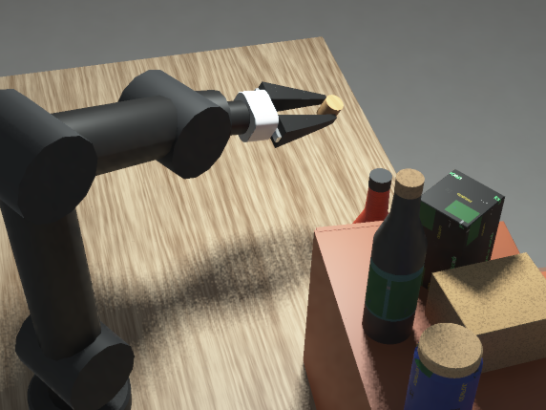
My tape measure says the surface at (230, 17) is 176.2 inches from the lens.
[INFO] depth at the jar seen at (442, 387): 52.3 inches.
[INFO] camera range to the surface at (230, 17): 176.2 inches.
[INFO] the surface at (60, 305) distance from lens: 62.4 inches.
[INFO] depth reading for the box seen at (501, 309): 58.9 inches.
